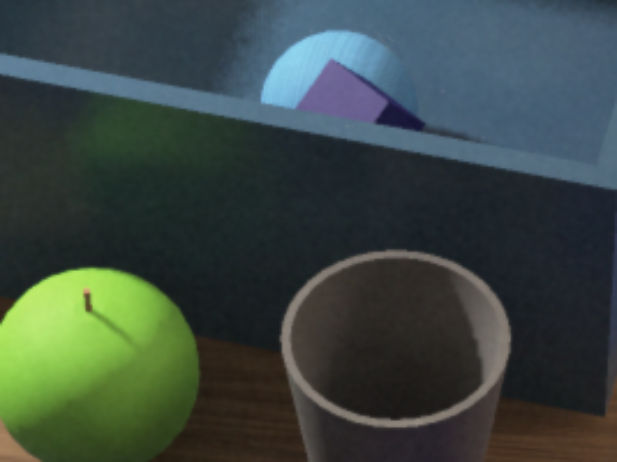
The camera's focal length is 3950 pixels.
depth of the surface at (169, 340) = 1.35 meters.
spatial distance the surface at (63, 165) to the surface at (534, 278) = 0.17 meters.
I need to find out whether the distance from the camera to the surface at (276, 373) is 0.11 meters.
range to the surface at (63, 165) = 1.37 meters.
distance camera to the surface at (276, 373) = 1.41 meters.
